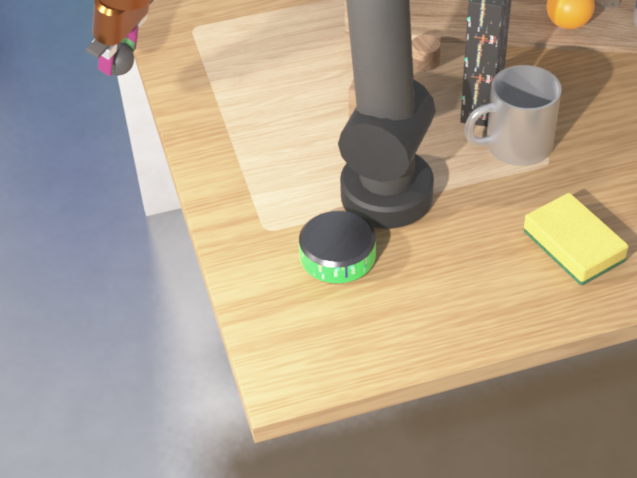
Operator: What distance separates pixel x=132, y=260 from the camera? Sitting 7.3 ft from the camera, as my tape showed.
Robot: 7.3 ft
